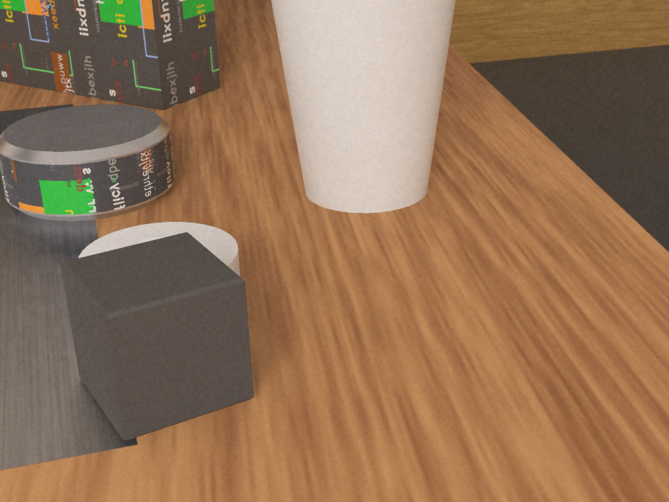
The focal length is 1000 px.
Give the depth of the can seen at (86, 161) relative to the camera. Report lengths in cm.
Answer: 46.5 centimeters.
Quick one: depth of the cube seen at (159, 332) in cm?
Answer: 30.6 centimeters.
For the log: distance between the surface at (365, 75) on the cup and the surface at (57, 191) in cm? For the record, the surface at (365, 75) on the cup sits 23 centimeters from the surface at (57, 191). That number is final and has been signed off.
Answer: 23 centimeters.
